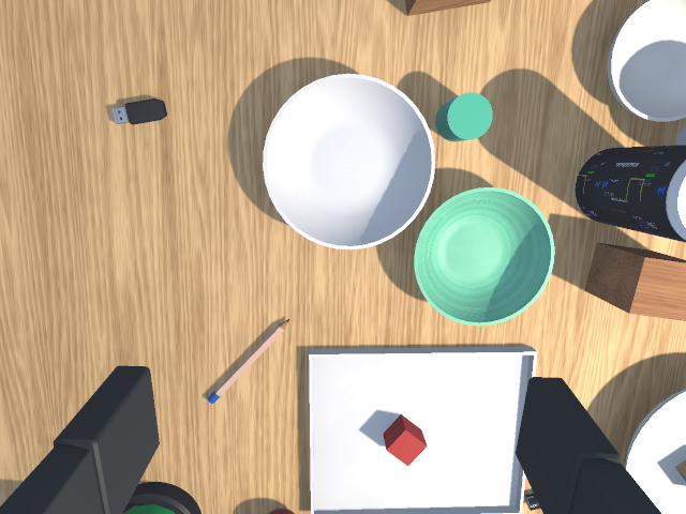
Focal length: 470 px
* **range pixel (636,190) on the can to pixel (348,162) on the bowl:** 22cm
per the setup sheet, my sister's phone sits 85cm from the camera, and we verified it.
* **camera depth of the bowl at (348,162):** 40cm
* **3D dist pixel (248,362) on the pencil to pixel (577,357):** 31cm
